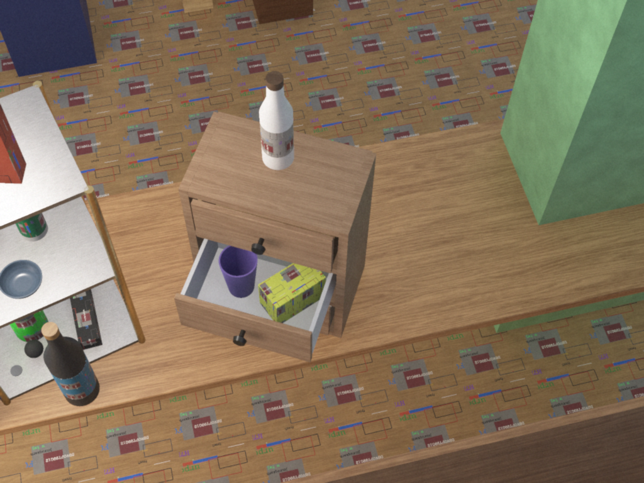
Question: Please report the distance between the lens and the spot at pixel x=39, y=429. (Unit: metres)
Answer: approximately 2.67 m

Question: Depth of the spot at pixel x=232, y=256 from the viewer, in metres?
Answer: approximately 1.98 m

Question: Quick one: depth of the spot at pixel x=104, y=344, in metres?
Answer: approximately 2.13 m

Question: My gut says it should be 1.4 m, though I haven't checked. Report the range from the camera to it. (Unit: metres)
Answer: approximately 2.13 m

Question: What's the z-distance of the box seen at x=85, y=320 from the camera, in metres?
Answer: approximately 2.12 m

